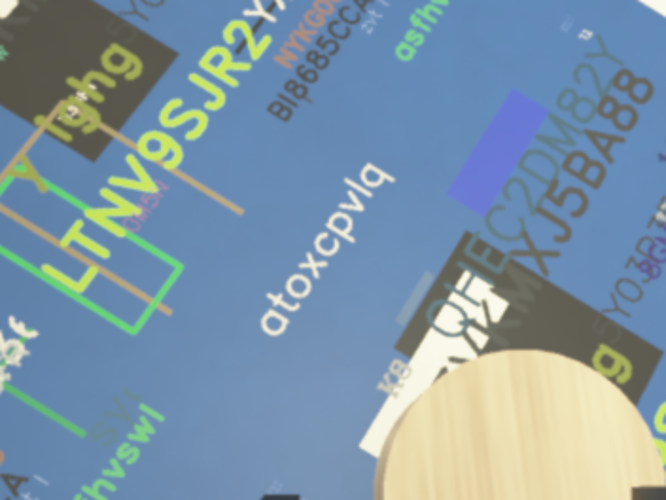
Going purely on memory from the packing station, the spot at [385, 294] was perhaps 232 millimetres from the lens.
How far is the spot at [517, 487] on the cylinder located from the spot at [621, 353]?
Somewhere around 60 millimetres.

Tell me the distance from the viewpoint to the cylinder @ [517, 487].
It's 175 millimetres away.

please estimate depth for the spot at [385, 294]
It's 220 millimetres away.

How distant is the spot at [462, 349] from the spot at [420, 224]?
Close to 35 millimetres.

